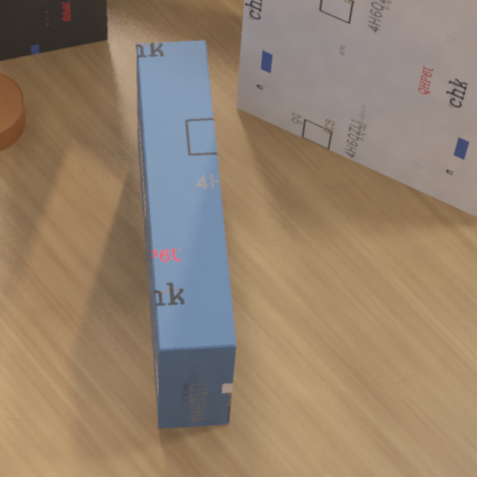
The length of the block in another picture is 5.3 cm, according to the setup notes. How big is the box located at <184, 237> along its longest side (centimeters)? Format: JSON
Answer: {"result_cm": 19.3}
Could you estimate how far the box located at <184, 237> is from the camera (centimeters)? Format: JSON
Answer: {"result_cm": 78}
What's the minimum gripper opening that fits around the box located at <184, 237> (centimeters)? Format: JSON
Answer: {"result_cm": 3.8}
